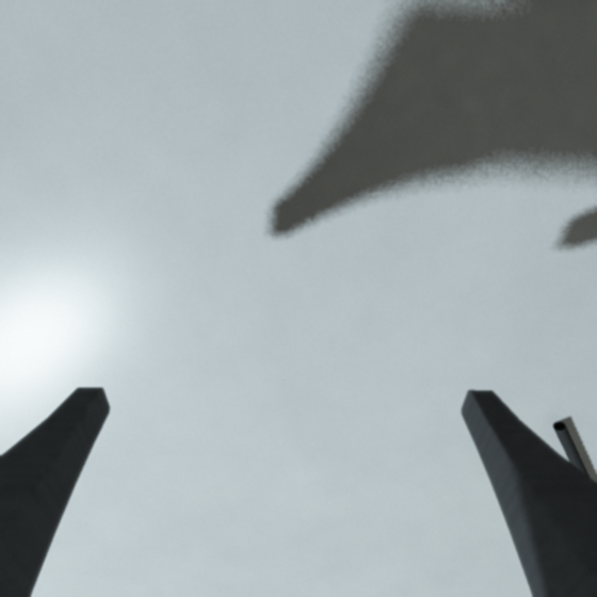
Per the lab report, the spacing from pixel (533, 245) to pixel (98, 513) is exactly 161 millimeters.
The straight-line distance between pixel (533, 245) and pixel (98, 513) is 161 millimeters.
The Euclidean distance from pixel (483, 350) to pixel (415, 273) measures 31 millimeters.
